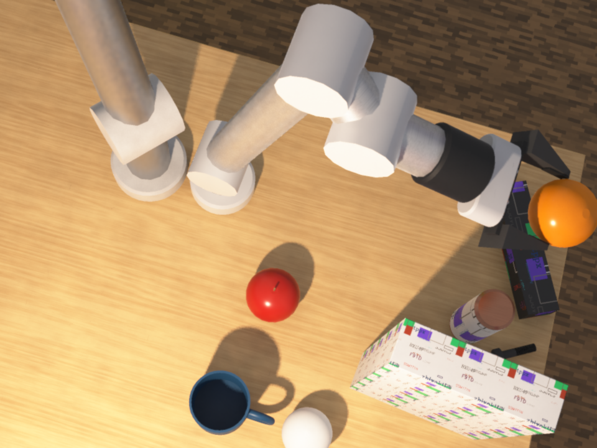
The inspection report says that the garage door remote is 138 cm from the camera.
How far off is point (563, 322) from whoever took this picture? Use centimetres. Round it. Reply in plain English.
Looks like 213 cm.
